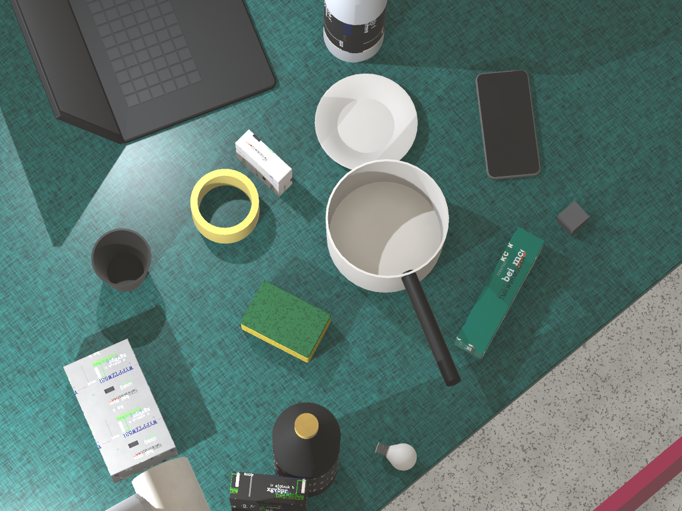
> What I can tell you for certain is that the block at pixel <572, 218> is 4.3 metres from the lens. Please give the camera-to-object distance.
4.3 metres
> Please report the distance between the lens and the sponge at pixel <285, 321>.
~4.23 metres
